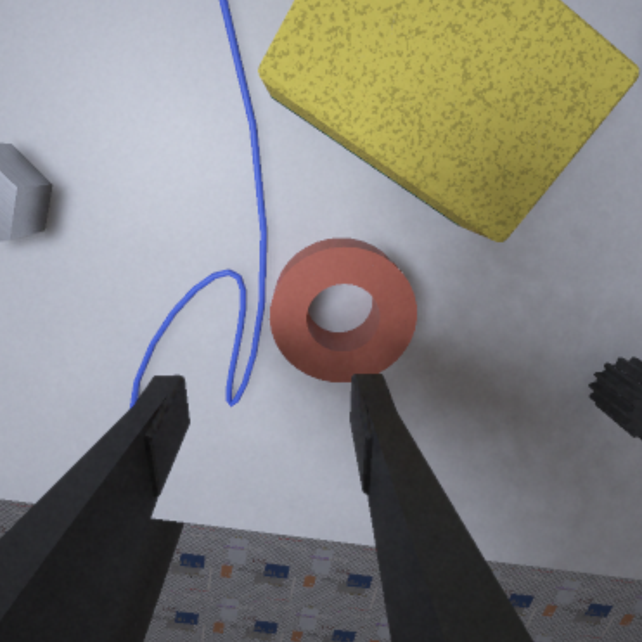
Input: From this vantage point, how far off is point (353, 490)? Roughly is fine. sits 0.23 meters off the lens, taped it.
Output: 0.23 meters
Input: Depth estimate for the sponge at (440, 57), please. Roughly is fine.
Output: 0.1 meters
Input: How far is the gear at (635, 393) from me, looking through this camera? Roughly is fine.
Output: 0.18 meters
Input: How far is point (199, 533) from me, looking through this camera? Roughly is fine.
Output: 1.53 meters
